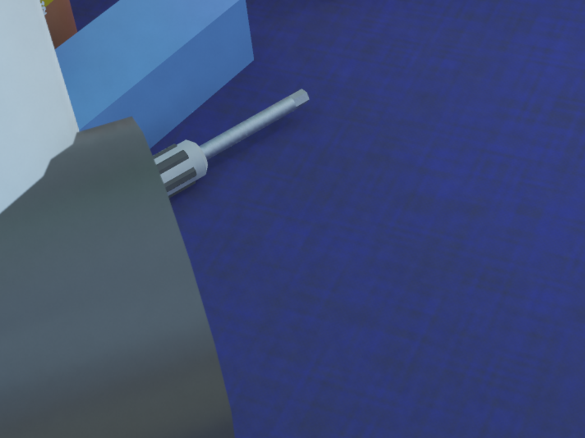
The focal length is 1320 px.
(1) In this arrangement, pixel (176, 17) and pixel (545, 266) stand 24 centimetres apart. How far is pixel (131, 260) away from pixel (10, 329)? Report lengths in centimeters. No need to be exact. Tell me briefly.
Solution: The segment joining pixel (131, 260) and pixel (10, 329) has a length of 4 centimetres.
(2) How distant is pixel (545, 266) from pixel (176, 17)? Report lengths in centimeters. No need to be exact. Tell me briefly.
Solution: A straight line from pixel (176, 17) to pixel (545, 266) would be 24 centimetres long.
